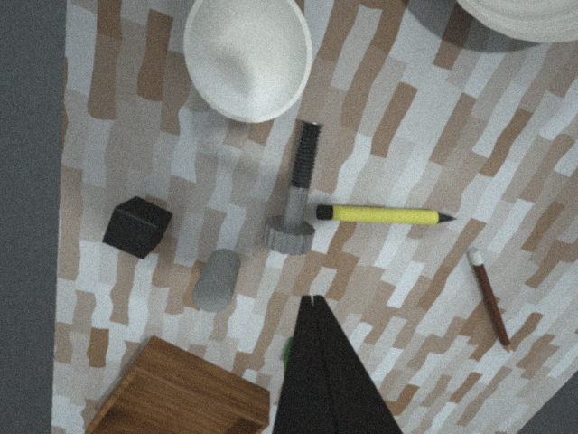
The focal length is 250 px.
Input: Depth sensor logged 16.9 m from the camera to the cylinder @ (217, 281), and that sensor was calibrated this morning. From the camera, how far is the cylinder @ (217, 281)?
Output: About 16.9 centimetres, going by the photo. Is 16.9 m a typo?
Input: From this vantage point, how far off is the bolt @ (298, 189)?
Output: 17 centimetres
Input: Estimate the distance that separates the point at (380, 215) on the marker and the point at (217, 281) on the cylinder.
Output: 13.2 centimetres
